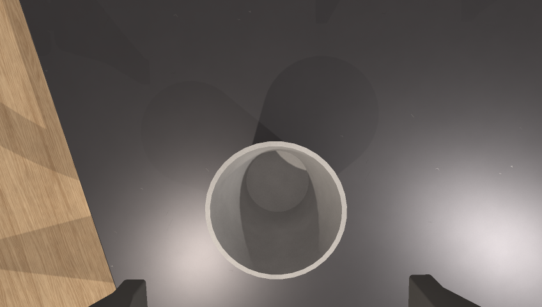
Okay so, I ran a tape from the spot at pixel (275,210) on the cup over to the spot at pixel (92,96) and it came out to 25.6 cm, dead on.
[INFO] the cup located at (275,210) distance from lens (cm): 41.2
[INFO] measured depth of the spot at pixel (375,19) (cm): 38.7
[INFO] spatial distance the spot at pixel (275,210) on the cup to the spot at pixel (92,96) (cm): 25.6
